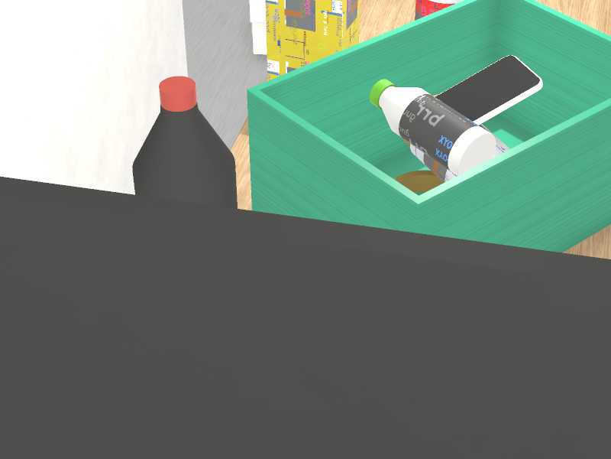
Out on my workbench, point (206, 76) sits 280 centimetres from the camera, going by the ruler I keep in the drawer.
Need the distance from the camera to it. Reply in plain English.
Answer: 280 centimetres from the camera.
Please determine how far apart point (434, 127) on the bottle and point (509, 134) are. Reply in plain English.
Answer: 29.7 centimetres
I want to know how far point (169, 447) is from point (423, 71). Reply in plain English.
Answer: I get 75.7 centimetres.
